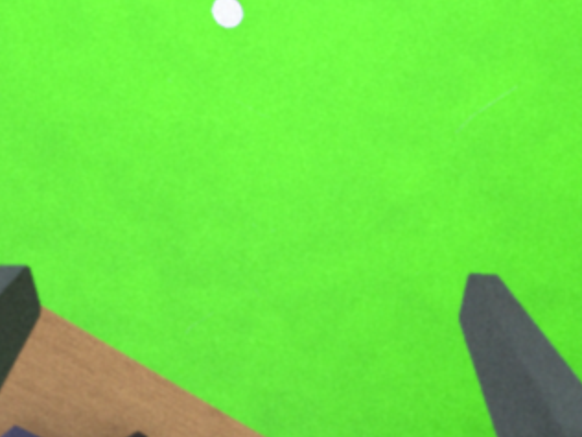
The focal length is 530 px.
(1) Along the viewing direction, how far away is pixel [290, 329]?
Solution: 23.3 inches or so.
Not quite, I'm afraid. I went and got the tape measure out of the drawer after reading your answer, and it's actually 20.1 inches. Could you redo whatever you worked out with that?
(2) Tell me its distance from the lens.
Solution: 20.1 inches, going by the figure you gave.
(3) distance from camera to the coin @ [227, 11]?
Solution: That's 12.9 inches.
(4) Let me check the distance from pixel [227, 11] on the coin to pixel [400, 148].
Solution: I get 5.9 inches.
